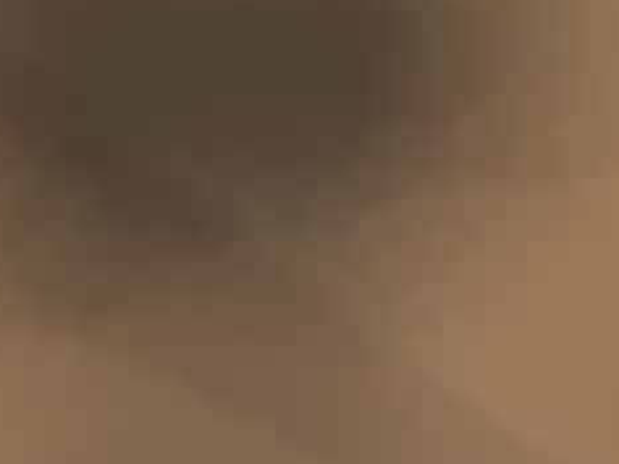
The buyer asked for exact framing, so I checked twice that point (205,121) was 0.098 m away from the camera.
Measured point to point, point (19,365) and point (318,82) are 0.043 m apart.
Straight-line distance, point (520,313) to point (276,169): 0.028 m.
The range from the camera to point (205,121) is 0.098 m.
